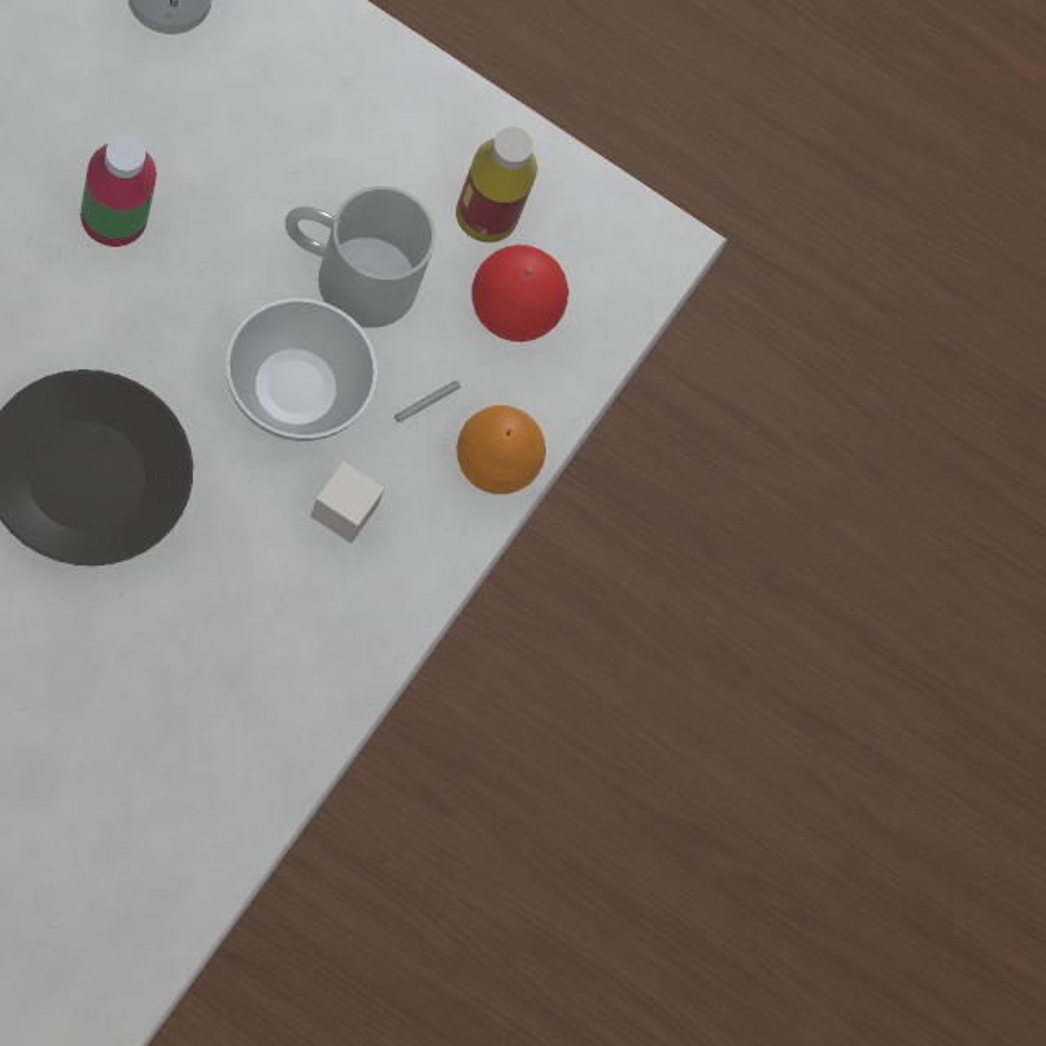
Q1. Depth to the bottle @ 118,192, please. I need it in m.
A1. 3.1 meters.

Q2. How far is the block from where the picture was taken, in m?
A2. 3.09 meters.

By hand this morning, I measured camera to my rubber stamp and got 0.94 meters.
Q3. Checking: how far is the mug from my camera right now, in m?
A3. 3.2 meters.

